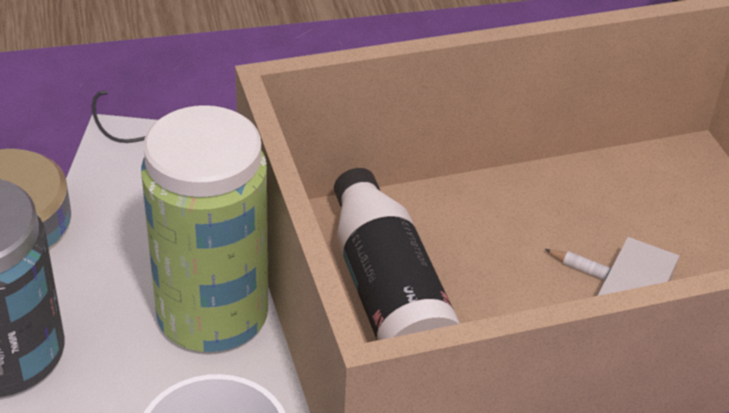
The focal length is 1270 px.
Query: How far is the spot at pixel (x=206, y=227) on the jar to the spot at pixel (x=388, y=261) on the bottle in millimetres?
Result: 129 millimeters
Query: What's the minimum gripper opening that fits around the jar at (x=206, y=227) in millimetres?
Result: 70 millimeters
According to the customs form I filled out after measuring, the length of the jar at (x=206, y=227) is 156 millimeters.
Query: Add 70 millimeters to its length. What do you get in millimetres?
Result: 226 millimeters
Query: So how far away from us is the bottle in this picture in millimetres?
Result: 793 millimeters
